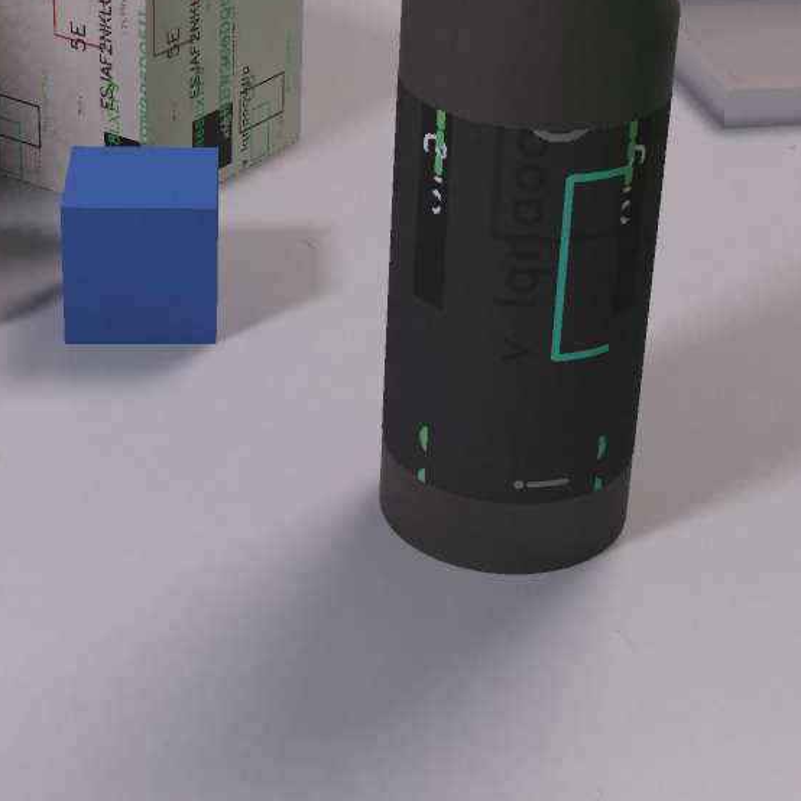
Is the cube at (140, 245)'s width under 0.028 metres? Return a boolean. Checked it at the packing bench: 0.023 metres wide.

True

